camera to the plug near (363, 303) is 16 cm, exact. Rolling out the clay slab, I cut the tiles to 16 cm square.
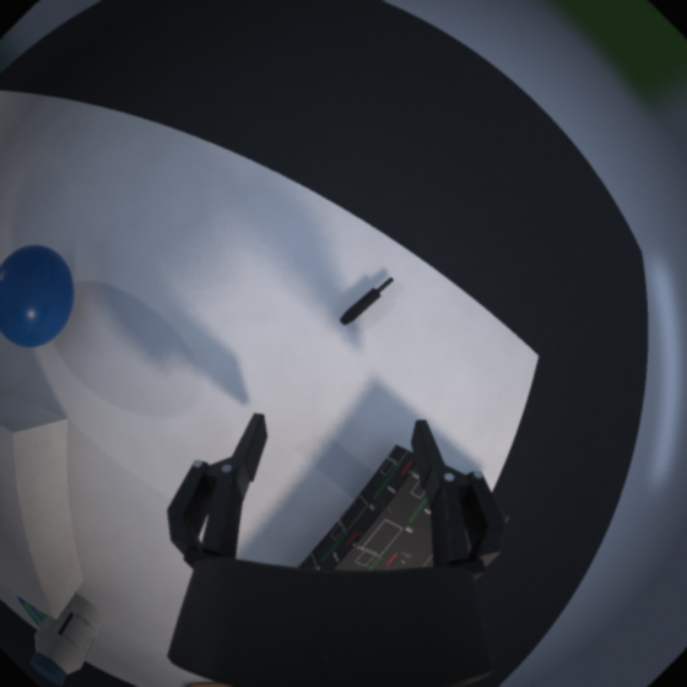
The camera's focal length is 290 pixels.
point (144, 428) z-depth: 12 cm
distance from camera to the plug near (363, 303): 16 cm
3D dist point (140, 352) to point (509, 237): 153 cm
